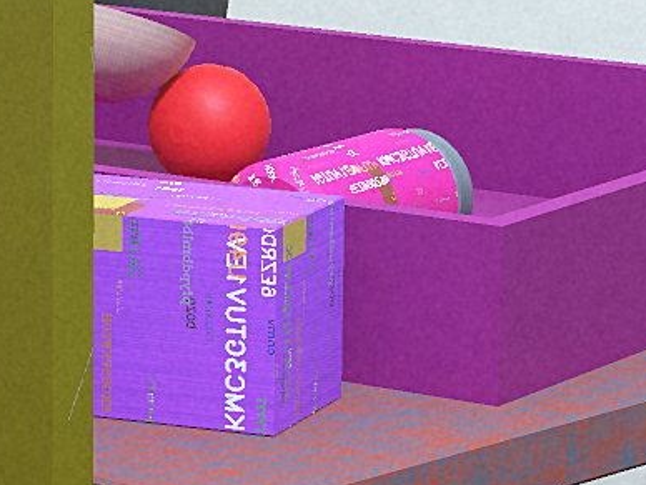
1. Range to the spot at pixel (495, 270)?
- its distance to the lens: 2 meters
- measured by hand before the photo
It's 2 meters away.
